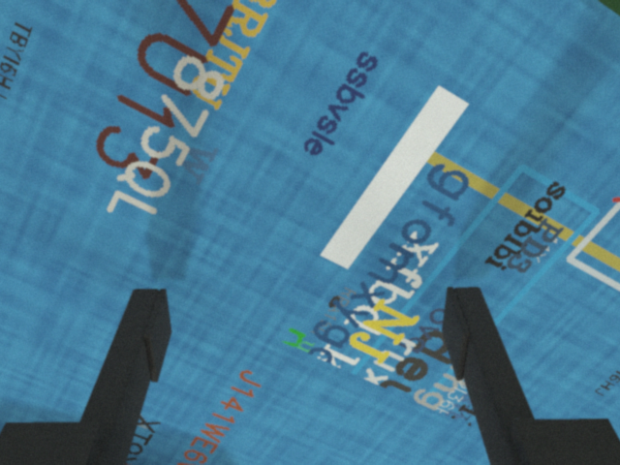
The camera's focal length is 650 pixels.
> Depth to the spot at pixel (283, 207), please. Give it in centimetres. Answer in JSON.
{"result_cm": 15.3}
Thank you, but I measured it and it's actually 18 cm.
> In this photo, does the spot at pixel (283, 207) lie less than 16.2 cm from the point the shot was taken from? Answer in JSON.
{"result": false}
